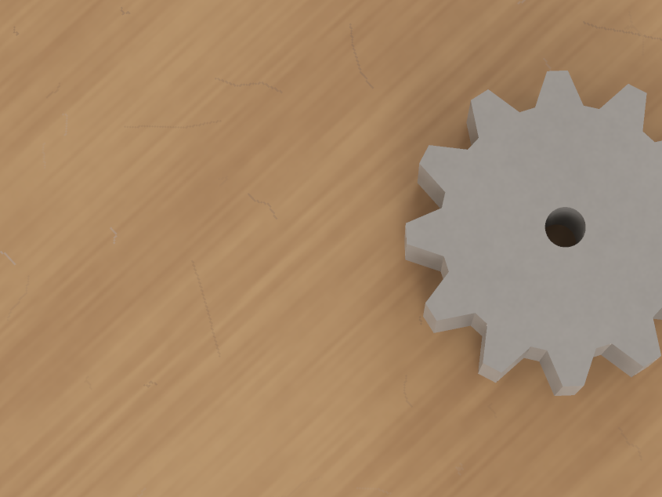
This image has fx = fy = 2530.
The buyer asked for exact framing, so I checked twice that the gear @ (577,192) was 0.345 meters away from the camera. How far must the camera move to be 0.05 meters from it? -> Going by the figure you gave, it's 0.295 meters.
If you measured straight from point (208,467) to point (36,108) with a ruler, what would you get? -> I get 0.057 meters.
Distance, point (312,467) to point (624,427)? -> I get 0.045 meters.
